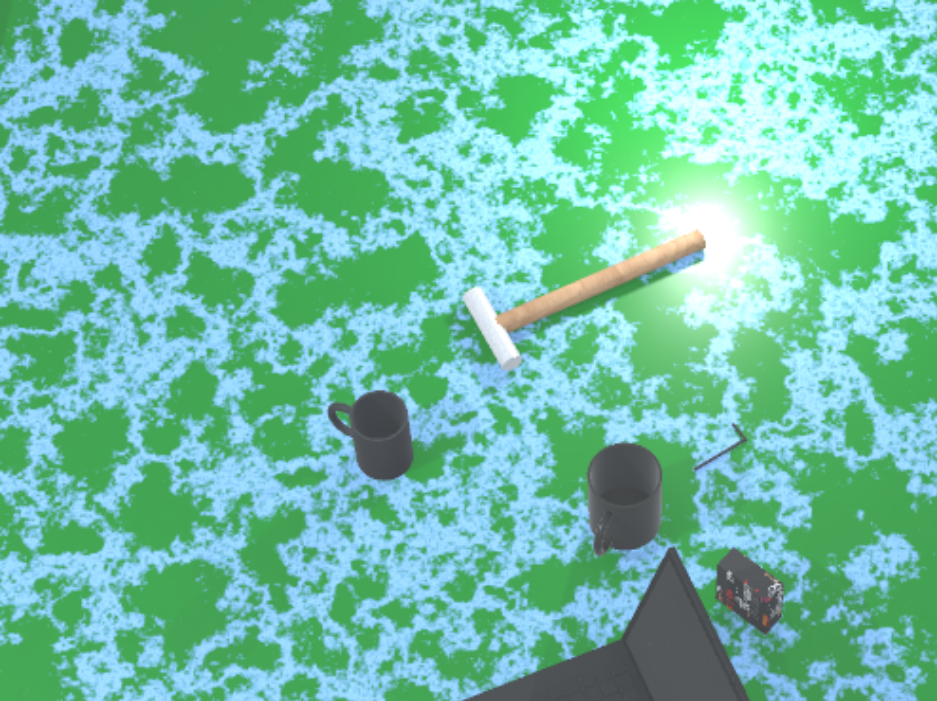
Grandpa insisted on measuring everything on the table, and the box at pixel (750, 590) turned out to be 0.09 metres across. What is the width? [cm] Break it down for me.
Physical size = 9.0 cm (as stated)
So the width is 9.0 cm.
